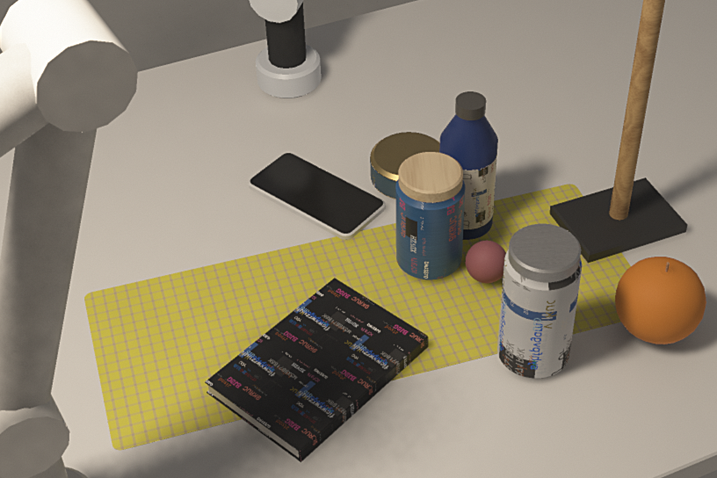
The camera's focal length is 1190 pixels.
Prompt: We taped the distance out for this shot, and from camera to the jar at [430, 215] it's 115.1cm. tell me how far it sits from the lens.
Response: 115.1cm

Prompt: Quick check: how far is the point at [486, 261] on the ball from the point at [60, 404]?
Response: 43.1cm

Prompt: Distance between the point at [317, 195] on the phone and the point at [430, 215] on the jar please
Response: 19.5cm

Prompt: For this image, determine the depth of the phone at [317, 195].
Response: 130.7cm

